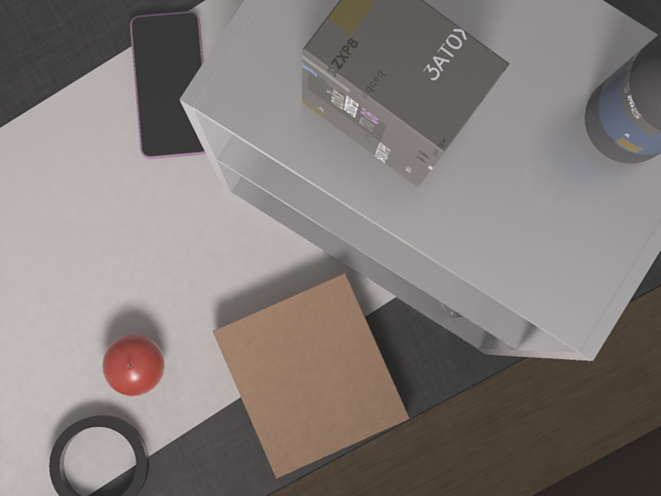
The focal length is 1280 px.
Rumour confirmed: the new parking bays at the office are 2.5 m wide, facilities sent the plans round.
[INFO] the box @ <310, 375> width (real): 0.14 m.
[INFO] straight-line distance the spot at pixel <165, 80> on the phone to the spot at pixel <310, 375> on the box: 0.34 m.
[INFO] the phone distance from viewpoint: 1.32 m.
